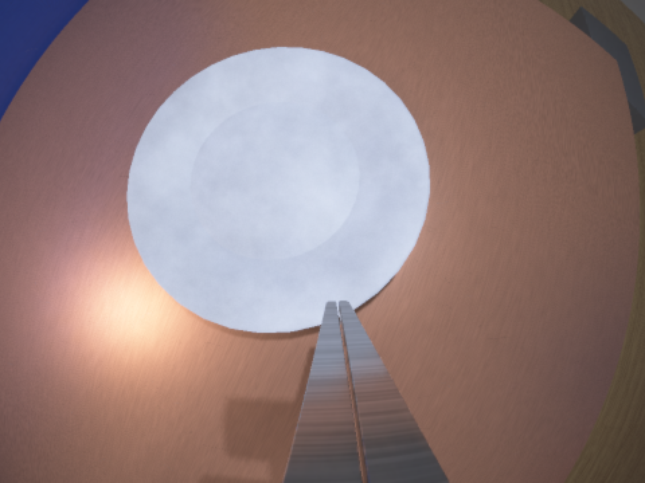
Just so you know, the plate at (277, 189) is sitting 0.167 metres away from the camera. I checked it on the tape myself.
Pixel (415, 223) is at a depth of 0.151 metres.
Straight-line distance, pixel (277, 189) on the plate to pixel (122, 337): 0.136 metres.
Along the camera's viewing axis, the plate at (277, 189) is 0.167 metres out.
